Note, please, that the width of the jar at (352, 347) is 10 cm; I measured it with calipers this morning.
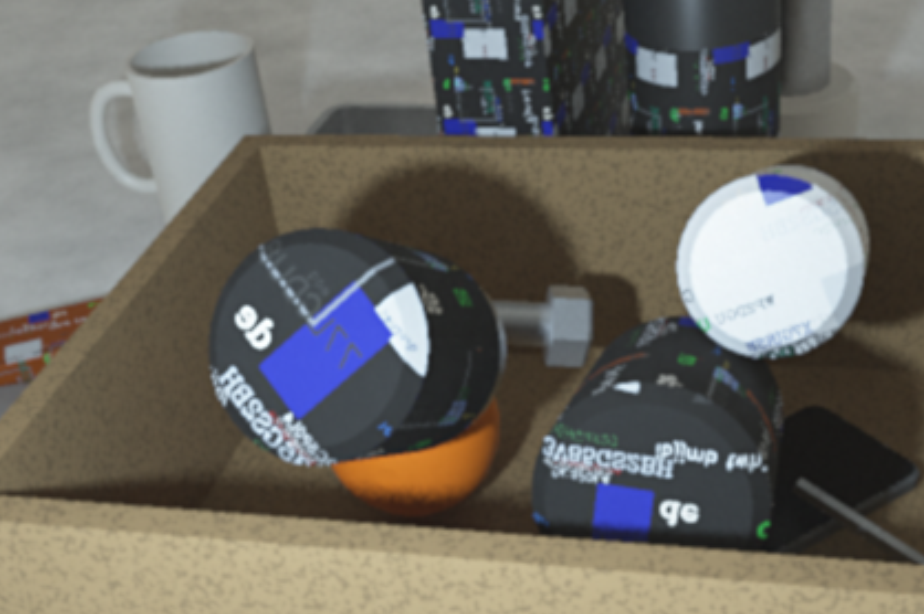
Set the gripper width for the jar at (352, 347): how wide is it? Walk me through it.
Actual span ≈ 10.0 cm (given)
Answer: 10.0 cm
